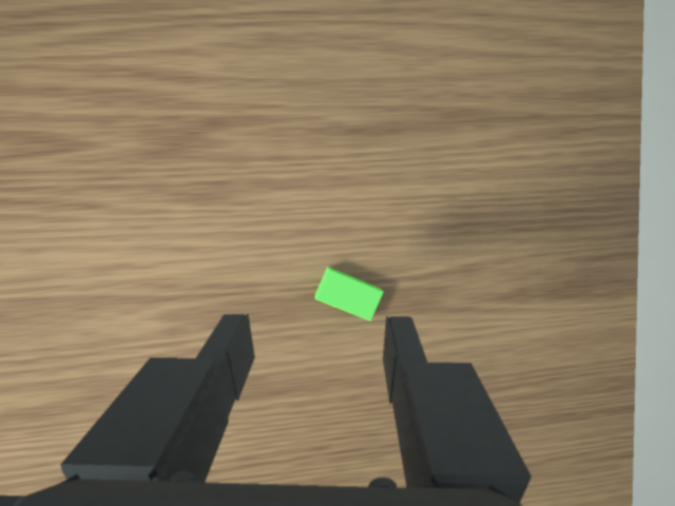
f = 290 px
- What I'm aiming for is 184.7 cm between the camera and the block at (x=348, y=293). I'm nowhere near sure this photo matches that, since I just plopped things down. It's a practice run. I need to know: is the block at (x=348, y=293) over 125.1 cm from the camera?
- No
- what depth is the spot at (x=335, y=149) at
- Roughly 19.5 cm
